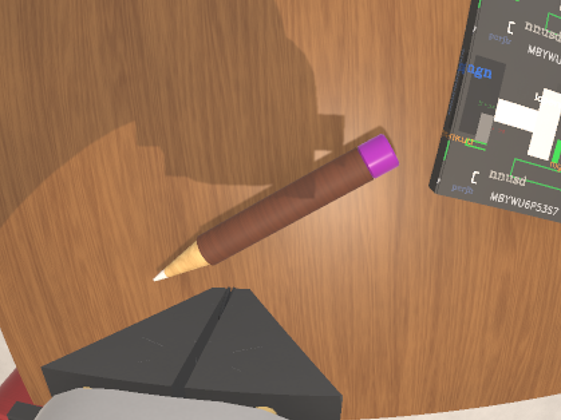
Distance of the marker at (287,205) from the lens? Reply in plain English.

Maybe 214 mm.

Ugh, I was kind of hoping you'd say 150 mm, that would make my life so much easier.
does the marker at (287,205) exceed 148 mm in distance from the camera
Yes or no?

Yes.

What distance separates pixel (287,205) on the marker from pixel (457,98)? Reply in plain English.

Just about 98 mm.

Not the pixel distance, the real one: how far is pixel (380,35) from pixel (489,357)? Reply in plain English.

Straight line: 207 mm.

